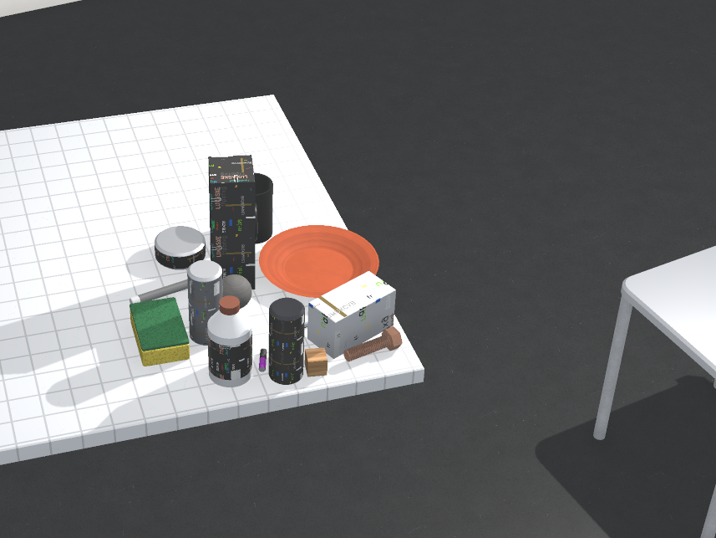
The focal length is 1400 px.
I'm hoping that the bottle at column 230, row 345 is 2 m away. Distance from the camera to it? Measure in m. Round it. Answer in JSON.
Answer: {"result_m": 2.1}
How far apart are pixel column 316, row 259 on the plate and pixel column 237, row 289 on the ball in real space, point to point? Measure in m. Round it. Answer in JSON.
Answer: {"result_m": 0.2}
